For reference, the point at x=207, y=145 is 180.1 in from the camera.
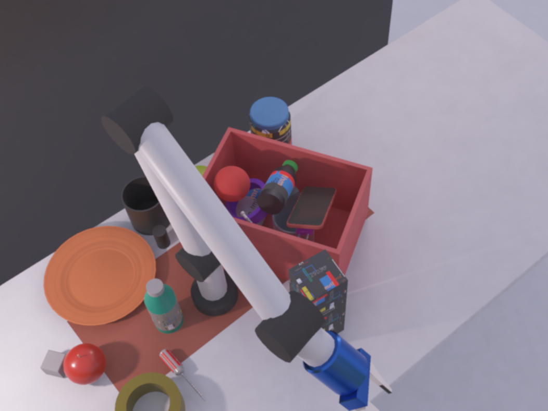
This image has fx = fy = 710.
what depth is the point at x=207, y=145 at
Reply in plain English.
The answer is 180.1 in.

